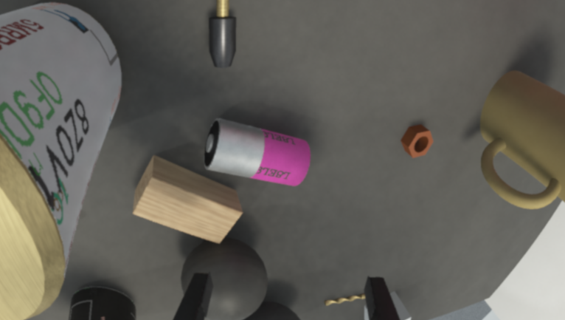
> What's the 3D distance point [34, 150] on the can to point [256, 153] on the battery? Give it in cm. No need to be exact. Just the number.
11
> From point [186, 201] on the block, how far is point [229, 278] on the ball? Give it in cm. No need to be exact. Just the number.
5
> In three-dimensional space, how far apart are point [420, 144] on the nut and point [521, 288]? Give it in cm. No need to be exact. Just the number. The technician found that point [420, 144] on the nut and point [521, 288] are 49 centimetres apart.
49
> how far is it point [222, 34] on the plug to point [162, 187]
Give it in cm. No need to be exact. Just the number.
8
